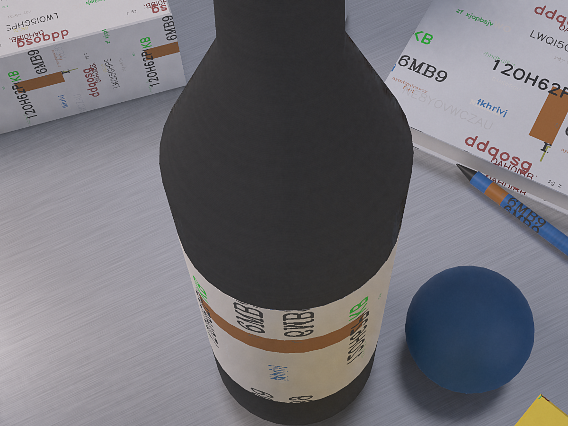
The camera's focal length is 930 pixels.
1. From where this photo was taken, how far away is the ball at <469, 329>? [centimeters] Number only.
38.9
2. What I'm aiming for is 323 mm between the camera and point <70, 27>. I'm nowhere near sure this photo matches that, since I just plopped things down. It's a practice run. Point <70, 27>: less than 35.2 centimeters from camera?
Nope.
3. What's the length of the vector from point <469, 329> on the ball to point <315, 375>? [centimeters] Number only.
7.3
